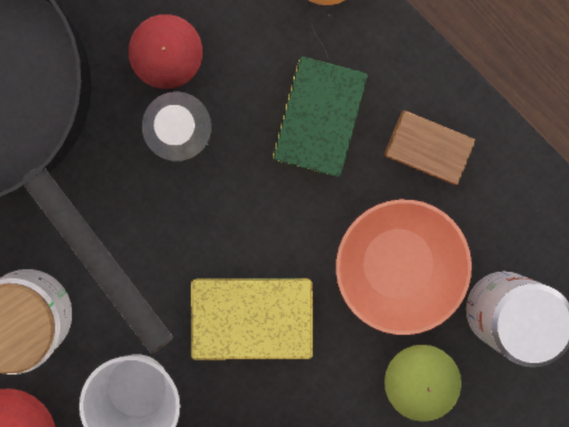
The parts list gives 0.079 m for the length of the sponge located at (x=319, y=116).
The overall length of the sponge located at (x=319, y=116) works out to 0.079 m.
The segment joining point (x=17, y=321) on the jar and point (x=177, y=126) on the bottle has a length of 0.182 m.
